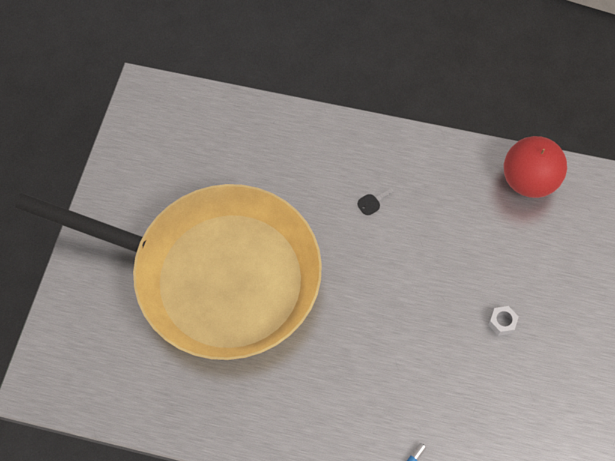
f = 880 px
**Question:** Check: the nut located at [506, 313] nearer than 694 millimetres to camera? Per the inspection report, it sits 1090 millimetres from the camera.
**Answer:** No.

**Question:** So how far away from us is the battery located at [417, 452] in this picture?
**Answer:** 1022 millimetres.

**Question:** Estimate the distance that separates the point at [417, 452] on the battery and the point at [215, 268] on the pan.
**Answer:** 338 millimetres.

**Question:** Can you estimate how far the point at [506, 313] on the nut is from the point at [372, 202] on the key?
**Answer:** 225 millimetres.

